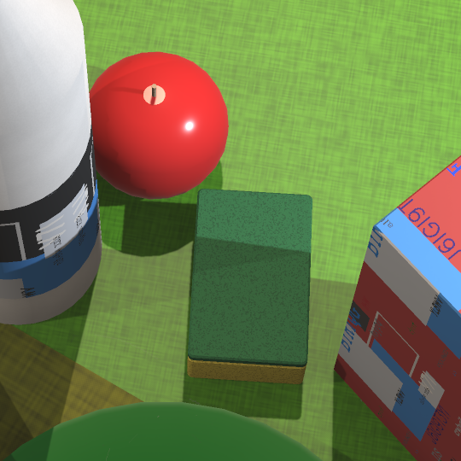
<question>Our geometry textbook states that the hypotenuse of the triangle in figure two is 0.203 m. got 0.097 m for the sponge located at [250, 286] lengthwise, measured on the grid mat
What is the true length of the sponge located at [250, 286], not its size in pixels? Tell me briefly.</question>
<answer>0.097 m.</answer>
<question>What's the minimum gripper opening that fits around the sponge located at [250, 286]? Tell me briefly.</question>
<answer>0.06 m</answer>
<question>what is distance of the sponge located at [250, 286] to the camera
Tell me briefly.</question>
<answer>Depth: 0.903 m.</answer>
